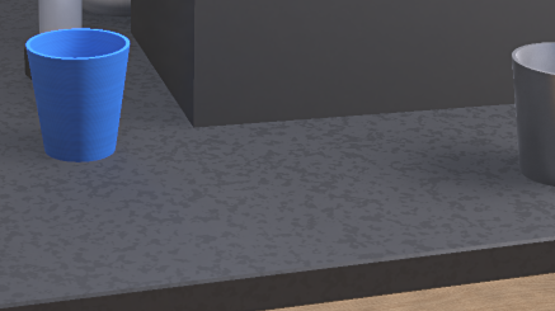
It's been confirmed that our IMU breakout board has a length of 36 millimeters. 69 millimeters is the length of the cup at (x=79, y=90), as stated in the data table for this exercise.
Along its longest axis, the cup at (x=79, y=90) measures 69 millimeters.
